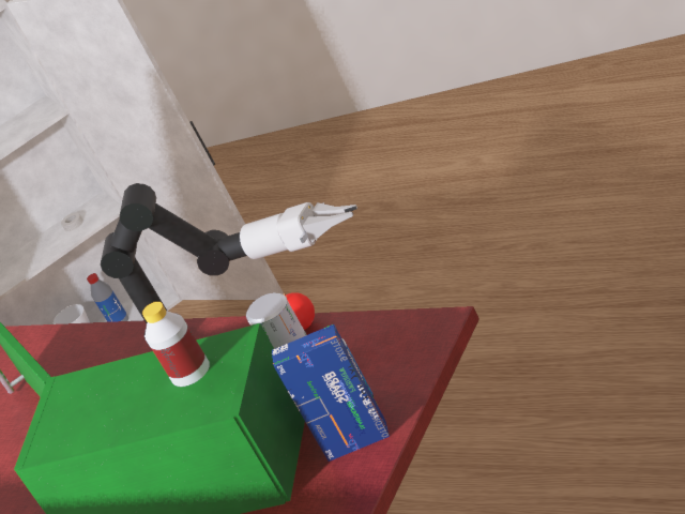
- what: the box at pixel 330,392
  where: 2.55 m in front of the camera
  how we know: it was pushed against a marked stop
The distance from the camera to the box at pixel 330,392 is 2.55 m.
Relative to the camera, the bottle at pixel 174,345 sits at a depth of 2.56 m.
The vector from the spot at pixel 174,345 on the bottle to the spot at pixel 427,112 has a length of 2.86 m.
